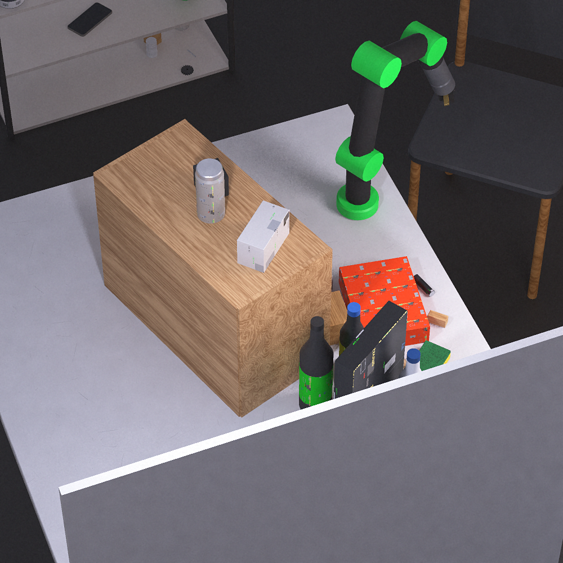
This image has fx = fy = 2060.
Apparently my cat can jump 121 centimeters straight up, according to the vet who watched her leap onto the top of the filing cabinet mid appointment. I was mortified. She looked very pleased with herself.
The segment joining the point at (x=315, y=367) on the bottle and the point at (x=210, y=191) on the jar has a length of 46 centimeters.
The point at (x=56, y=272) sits 498 centimeters from the camera.
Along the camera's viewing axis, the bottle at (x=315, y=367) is 457 centimeters out.
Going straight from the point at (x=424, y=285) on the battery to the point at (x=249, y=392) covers 56 centimeters.
